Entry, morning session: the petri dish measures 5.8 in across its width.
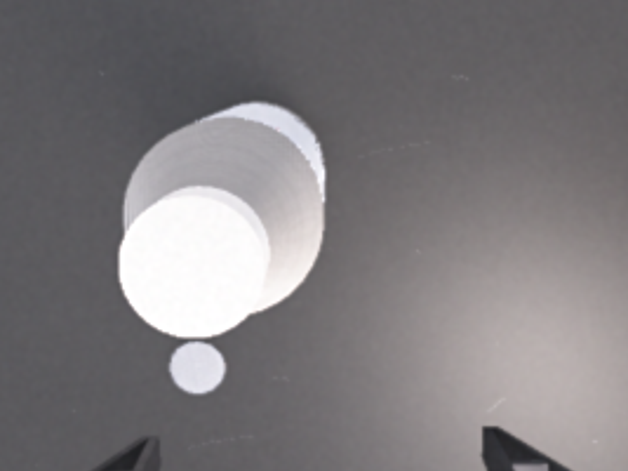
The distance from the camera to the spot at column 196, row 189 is 6 in.
